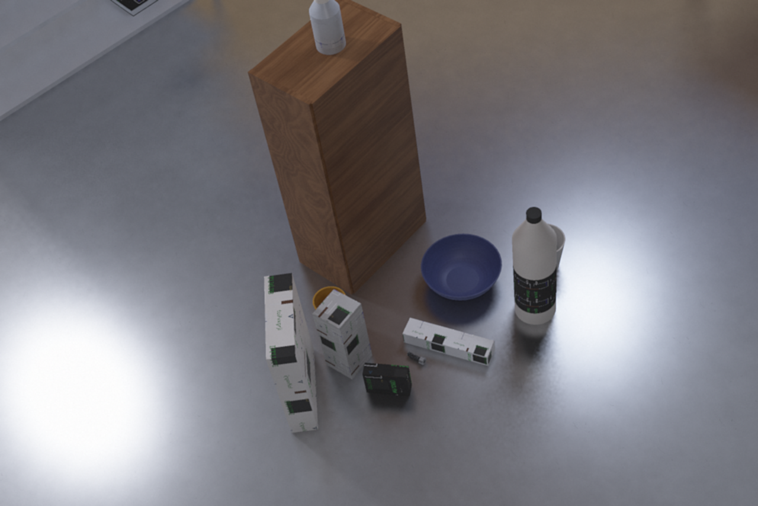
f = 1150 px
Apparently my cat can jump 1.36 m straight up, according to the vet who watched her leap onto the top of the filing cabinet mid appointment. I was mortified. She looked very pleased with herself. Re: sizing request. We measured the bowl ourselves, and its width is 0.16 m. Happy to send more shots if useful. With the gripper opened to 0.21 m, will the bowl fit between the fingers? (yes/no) yes
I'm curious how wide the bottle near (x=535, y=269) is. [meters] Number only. 0.08
